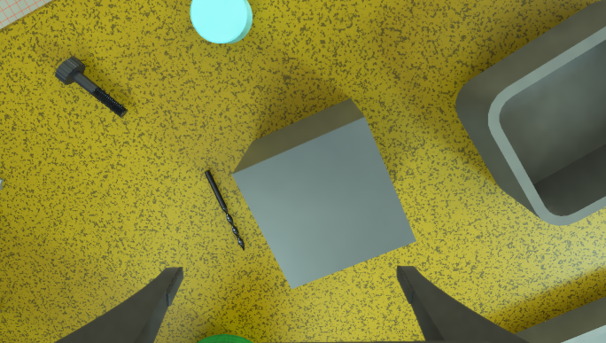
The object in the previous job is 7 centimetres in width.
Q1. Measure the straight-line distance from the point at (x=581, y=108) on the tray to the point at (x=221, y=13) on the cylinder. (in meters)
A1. Around 0.195 m.

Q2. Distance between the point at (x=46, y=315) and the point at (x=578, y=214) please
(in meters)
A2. Somewhere around 0.316 m.

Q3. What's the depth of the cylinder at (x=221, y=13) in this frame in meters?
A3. The cylinder at (x=221, y=13) sits about 0.184 m away.

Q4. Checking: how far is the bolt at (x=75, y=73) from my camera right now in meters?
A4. Around 0.204 m.

